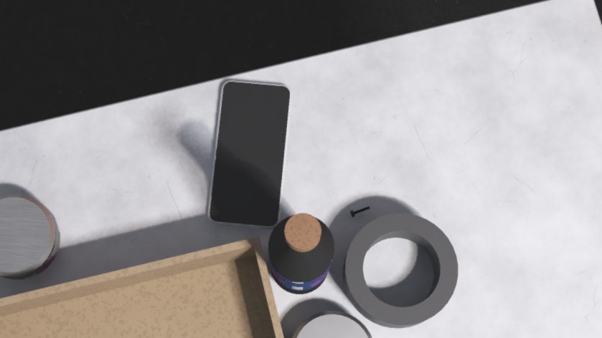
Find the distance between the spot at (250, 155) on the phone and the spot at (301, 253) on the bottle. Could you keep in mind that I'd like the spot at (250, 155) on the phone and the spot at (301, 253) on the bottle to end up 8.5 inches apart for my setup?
9.5 inches

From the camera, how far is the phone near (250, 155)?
43.2 inches

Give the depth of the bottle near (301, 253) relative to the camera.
34.6 inches

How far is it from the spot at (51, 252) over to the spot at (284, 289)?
9.4 inches

